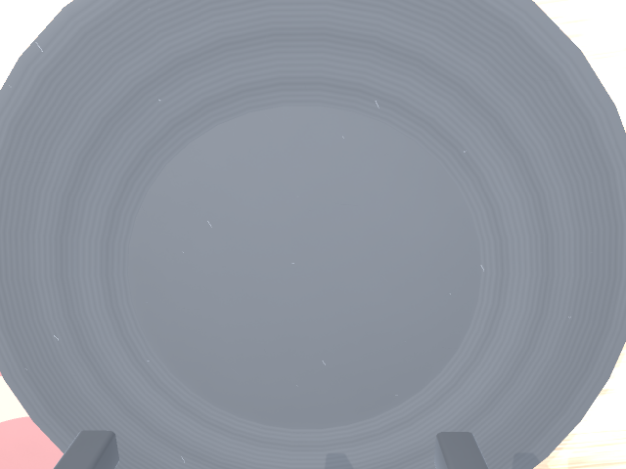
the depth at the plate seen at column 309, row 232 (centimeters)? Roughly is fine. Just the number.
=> 19
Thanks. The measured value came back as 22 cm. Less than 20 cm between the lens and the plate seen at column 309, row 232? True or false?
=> False
